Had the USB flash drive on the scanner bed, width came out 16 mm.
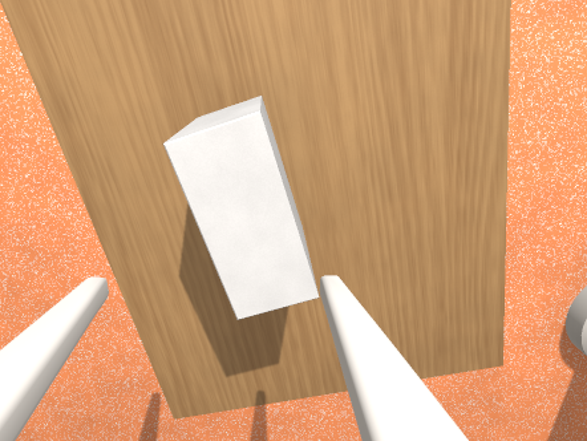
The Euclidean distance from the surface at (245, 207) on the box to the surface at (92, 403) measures 289 mm.
